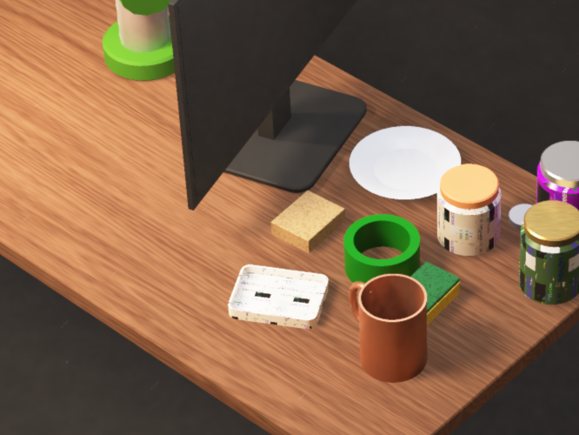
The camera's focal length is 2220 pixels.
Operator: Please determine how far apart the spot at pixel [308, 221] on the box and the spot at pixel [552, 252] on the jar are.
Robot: About 0.36 m
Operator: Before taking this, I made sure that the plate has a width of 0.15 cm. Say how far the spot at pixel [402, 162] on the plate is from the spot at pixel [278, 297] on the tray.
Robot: About 0.32 m
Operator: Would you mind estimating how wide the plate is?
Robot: It looks closer to 0.15 m, so I'd double-check that 0.15 cm.
